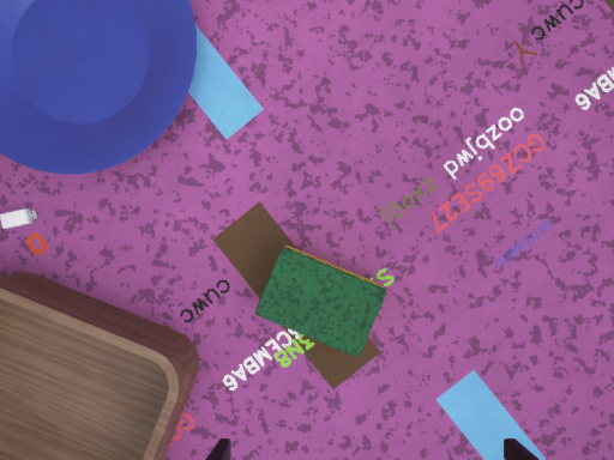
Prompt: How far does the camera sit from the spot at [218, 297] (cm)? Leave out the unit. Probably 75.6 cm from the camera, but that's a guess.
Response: 36.6

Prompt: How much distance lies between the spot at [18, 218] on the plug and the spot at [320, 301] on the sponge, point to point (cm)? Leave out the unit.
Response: 25.7

